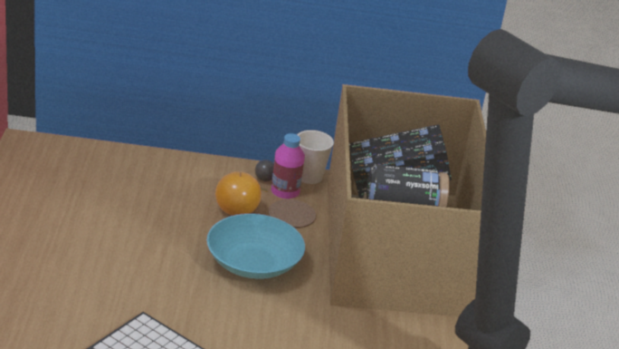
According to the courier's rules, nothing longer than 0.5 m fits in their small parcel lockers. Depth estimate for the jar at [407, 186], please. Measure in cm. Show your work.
True span ≈ 13.9 cm
Edges: (367, 181), (448, 189)
Span in the image = √((448 − 367)² + (189 − 181)²) = 81 px
Focal length ≈ 1220 px
Depth = focal length × true span / span in the image = 1220 × 13.9 / 81 = 209.4 cm
